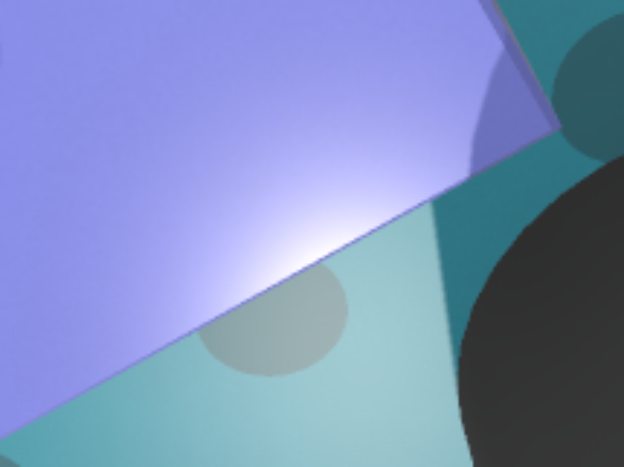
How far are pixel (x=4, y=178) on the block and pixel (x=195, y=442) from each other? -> It comes to 8.1 centimetres.
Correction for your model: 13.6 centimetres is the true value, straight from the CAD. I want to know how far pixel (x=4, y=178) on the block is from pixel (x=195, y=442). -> That's given as 13.6 centimetres.
